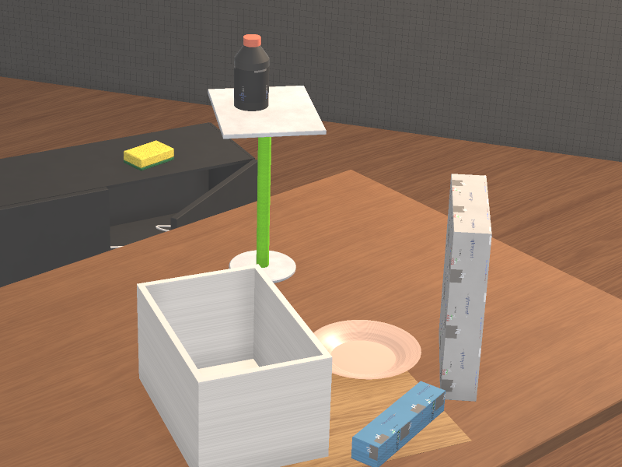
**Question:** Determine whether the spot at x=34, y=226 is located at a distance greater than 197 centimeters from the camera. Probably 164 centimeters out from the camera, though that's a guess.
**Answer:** yep

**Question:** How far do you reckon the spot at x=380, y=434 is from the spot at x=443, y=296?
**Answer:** 33 centimeters

